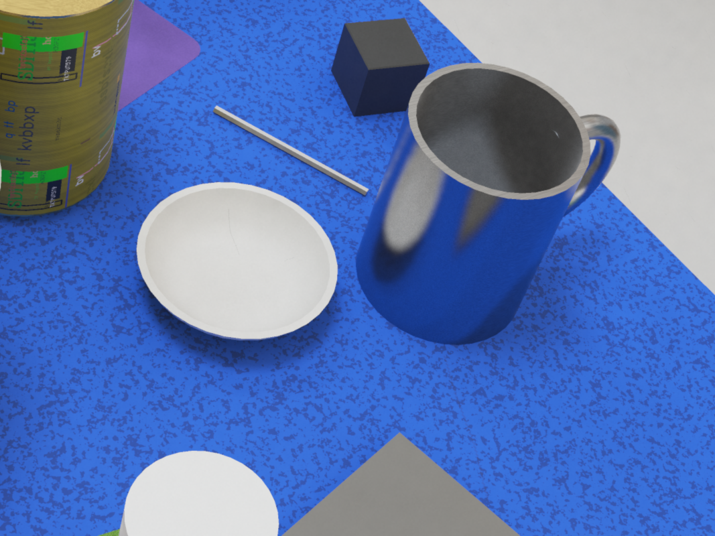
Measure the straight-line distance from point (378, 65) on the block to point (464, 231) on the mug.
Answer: Just about 12.7 cm.
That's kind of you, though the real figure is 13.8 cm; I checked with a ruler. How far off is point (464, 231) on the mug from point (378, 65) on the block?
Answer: Straight line: 13.8 cm.
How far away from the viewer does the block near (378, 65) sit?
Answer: The camera is 70.8 cm from the block near (378, 65).
